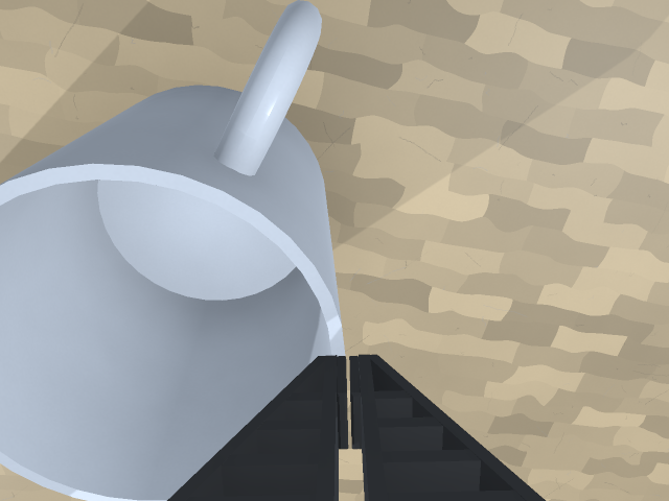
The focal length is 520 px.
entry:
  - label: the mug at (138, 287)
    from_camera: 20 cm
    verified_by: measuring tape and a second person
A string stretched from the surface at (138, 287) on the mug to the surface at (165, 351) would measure 3 cm.
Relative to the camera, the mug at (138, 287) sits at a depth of 20 cm.
